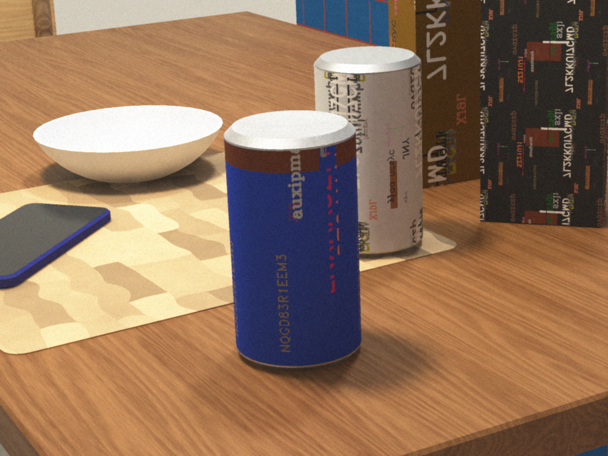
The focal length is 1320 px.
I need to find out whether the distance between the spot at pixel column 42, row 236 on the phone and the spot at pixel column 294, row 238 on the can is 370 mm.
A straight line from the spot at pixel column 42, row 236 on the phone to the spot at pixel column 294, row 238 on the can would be 275 mm long.
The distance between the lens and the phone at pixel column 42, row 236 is 864 mm.
